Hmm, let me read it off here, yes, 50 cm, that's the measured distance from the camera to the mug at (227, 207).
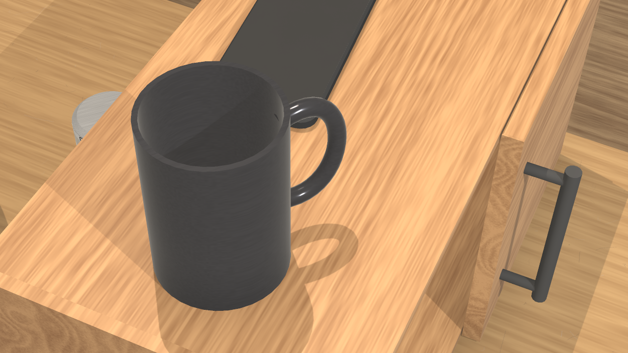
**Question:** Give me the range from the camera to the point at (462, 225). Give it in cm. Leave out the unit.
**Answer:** 86.9

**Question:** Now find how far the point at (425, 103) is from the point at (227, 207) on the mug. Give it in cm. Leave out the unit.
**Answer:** 20.6

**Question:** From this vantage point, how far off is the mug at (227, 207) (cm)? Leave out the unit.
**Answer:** 50

